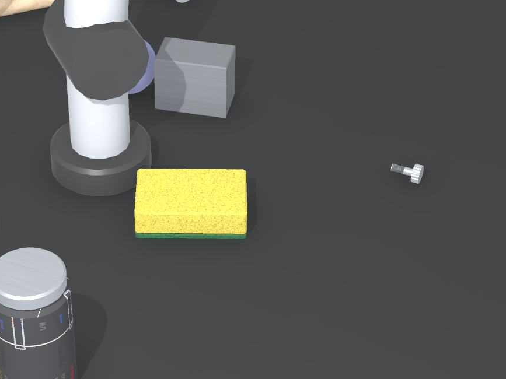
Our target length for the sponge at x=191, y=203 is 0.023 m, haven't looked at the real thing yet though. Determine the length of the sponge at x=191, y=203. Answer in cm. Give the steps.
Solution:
Distance ≈ 133.2 cm
Opposite edges: (135, 203), (246, 204)
Size in pixels = √((246 − 135)² + (204 − 203)²) = 111 px
Focal length ≈ 1370 px
True size = distance × size in pixels / focal length = 133.2 × 111 / 1370 = 10.8 cm
